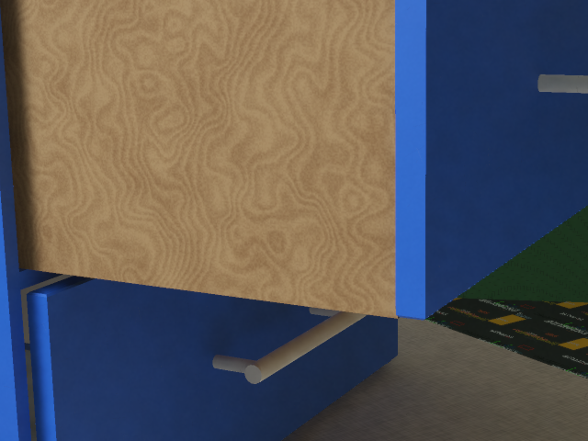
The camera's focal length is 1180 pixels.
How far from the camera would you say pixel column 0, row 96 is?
51.1 centimeters.
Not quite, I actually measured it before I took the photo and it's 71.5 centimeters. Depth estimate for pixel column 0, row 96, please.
71.5 centimeters.
